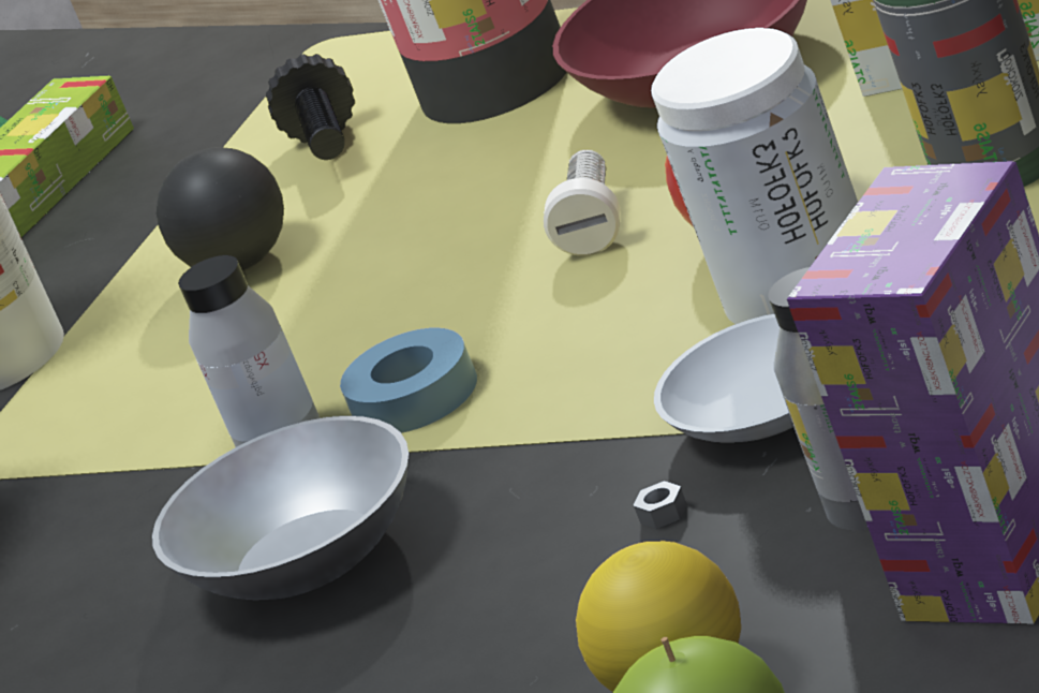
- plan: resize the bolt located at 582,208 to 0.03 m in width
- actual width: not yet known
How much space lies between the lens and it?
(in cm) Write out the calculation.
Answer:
Actual size ≈ 3.6 cm
Opposite edges: (546, 203), (618, 203)
Size in pixels = 618 − 546 = 72 px
Focal length ≈ 3940 px
Depth = focal length × actual size ÷ size in pixels = 3940 × 3.6 ÷ 72 = 197.0 cm
